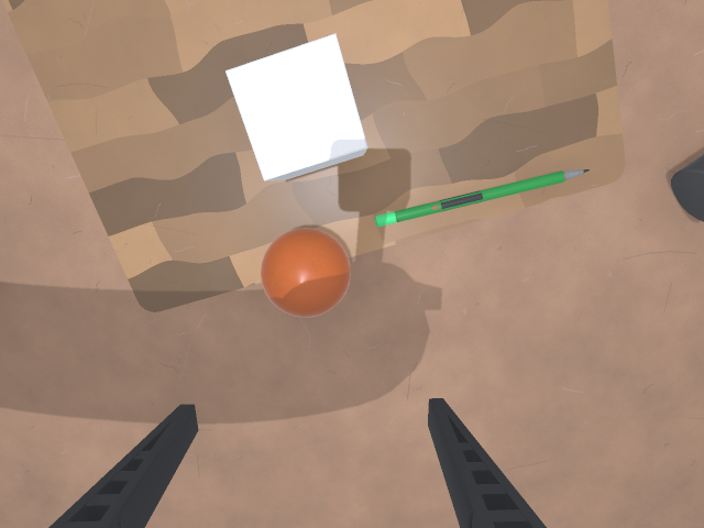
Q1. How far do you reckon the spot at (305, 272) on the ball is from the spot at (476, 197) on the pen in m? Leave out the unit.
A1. 0.126

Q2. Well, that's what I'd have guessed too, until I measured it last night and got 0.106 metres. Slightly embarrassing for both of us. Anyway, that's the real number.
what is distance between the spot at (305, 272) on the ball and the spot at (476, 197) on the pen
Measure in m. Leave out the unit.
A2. 0.106

